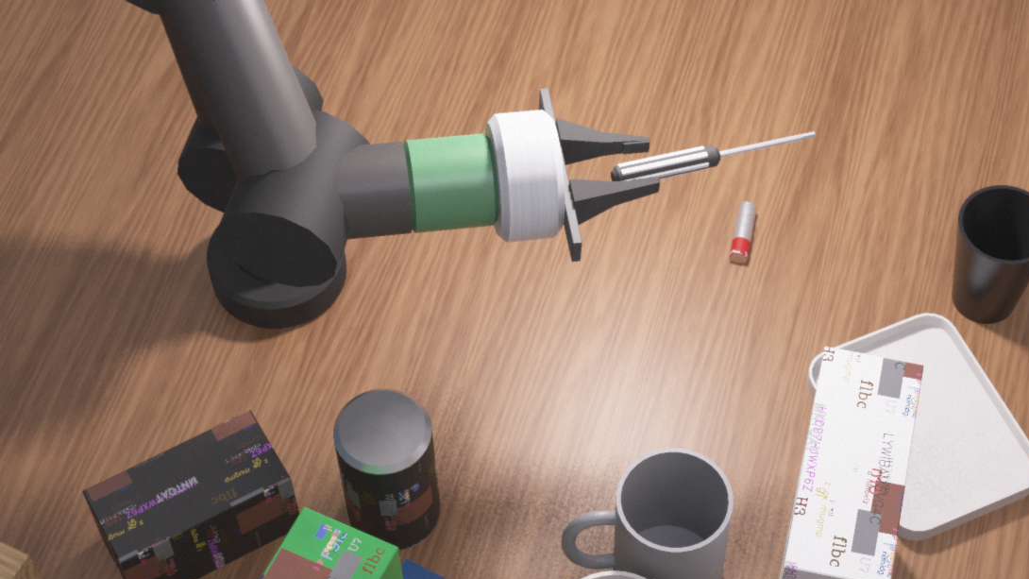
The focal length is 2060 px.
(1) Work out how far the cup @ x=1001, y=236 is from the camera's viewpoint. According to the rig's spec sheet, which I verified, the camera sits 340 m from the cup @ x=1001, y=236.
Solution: It looks closer to 1.56 m, so I'd double-check that 340 m.
